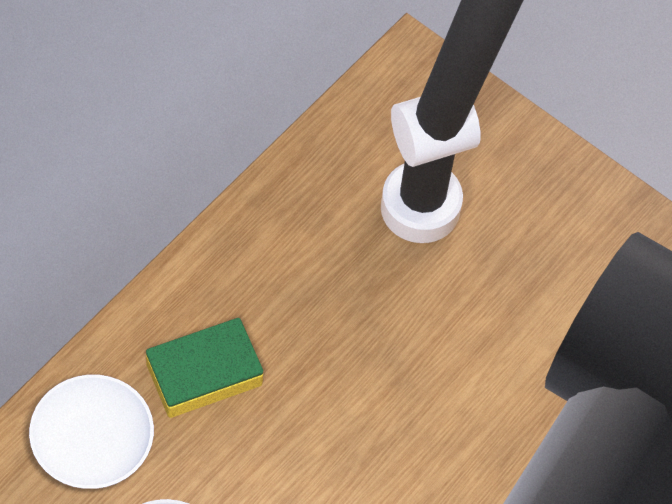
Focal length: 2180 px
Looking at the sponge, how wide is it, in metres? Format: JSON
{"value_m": 0.07}
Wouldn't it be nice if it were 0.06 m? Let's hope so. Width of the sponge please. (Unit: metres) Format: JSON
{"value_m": 0.07}
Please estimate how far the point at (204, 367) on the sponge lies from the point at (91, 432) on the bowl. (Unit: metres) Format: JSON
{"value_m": 0.12}
